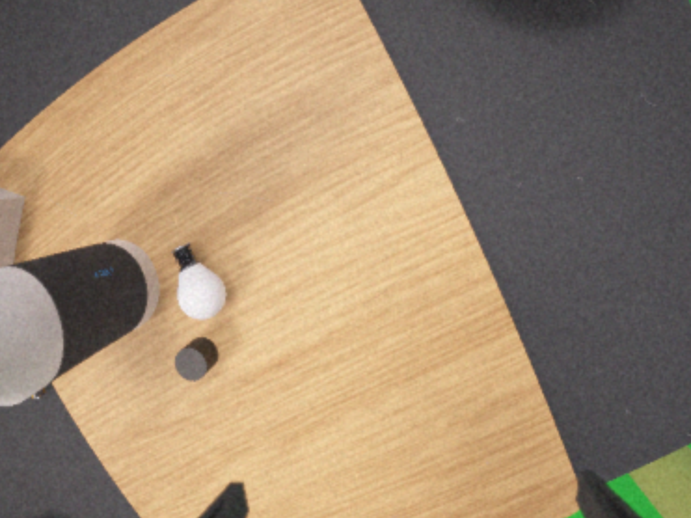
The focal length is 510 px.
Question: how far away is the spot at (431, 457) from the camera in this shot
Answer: 27.4 cm

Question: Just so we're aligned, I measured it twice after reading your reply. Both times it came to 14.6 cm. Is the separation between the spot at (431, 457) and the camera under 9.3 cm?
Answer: nope

